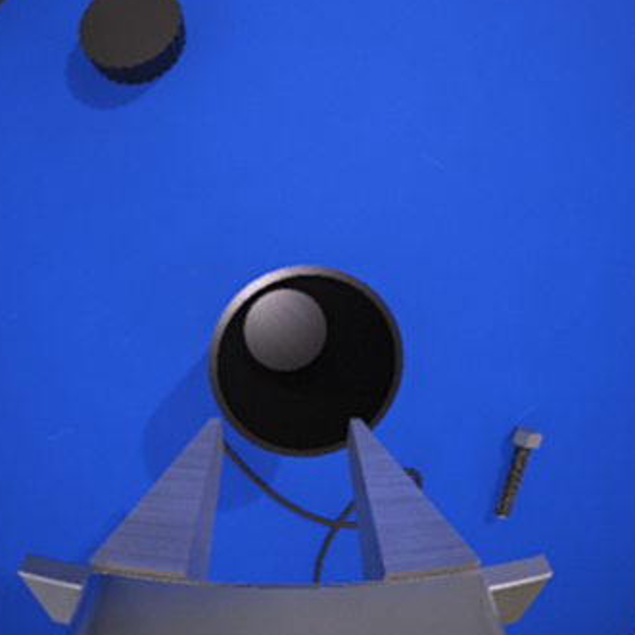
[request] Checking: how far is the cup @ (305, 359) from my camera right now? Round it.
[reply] 25 cm
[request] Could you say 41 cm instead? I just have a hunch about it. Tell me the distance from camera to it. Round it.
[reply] 25 cm
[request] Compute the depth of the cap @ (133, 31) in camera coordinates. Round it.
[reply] 19 cm
